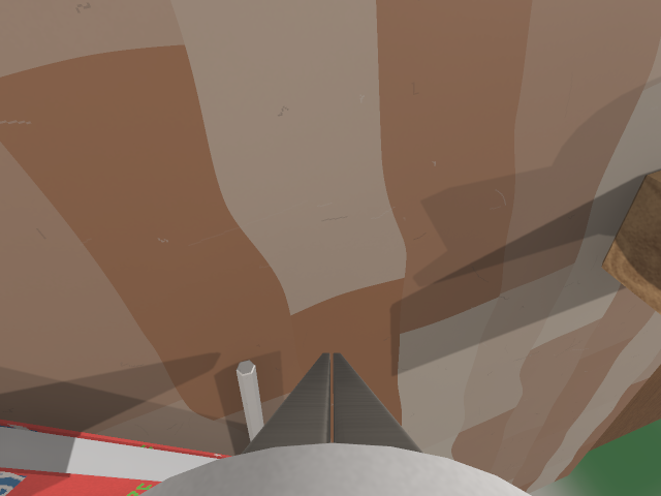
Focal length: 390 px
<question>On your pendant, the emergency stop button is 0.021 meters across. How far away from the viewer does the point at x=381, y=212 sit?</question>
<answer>0.101 meters</answer>
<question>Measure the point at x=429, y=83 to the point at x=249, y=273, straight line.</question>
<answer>0.061 meters</answer>
